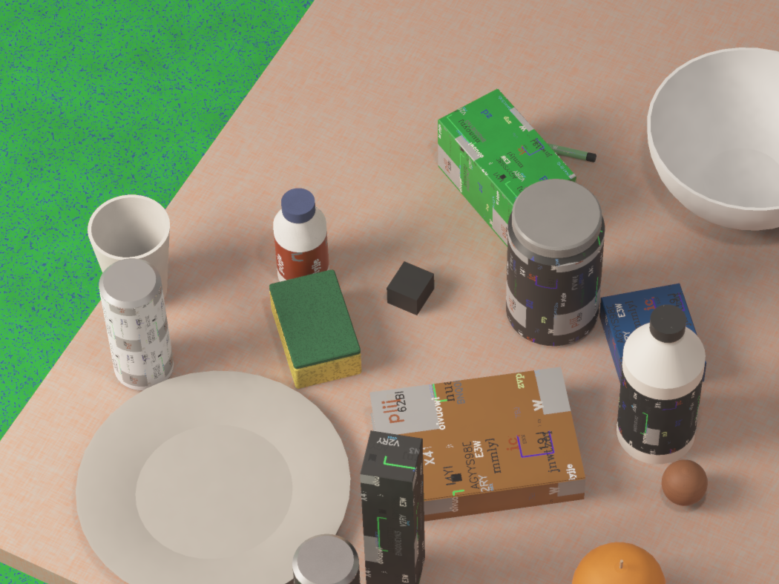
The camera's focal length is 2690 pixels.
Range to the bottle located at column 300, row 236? 2.39m
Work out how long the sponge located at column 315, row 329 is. 0.1m
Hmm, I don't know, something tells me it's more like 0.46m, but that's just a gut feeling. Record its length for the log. 0.1m
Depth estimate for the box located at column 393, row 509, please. 2.15m
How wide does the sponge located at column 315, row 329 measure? 0.06m
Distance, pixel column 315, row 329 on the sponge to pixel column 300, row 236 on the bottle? 0.08m
